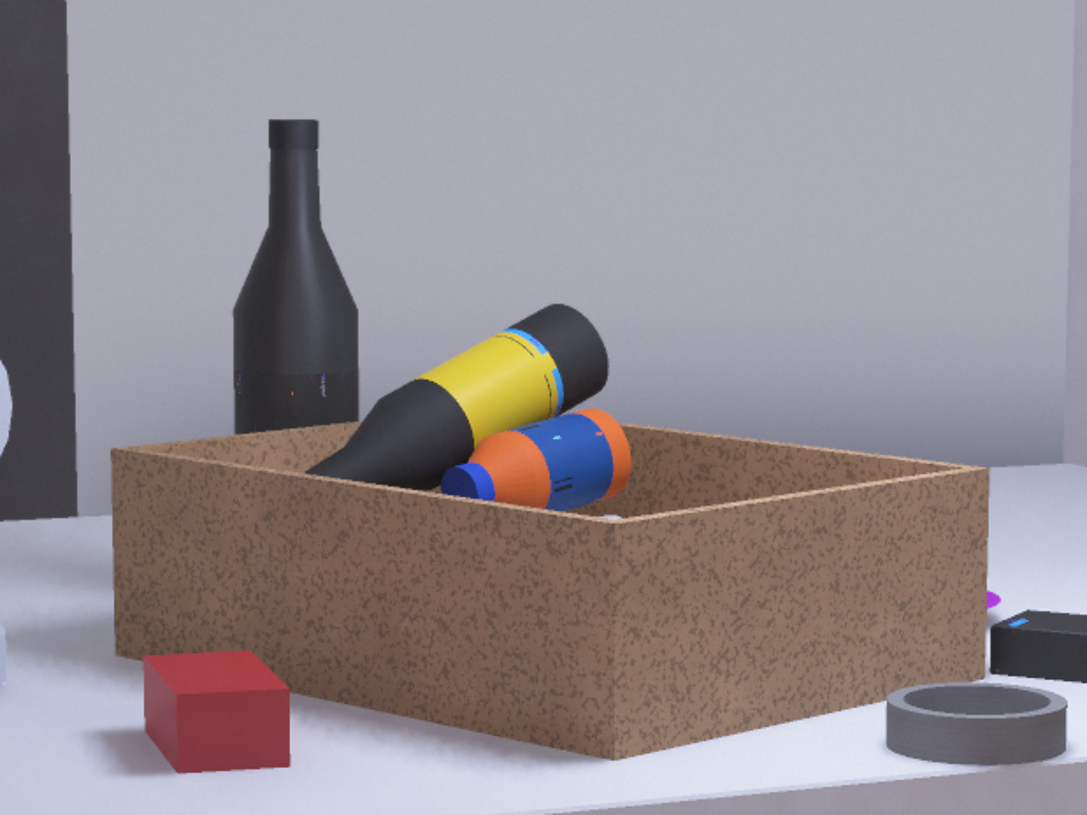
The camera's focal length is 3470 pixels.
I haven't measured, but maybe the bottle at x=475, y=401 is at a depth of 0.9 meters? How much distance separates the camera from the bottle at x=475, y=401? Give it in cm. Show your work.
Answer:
Actual size ≈ 5.1 cm
Endpoints: (431, 370), (475, 446)
Size in pixels = √((475 - 431)² + (446 - 370)²) = 88 px
Distance from the camera = focal length × actual size / size in pixels = 3470 × 5.1 / 88 = 201.1 cm
